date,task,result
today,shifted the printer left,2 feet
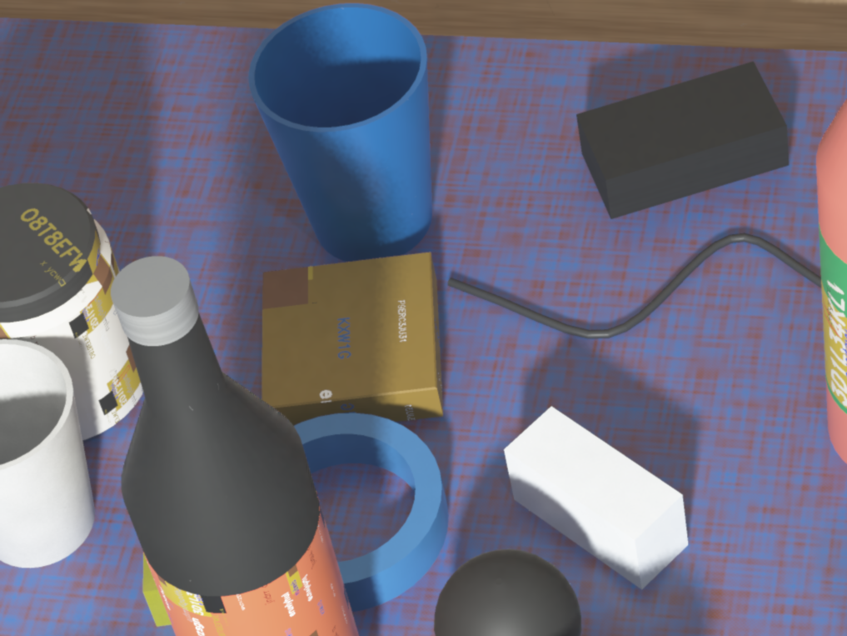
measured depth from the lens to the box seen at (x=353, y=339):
4 feet.
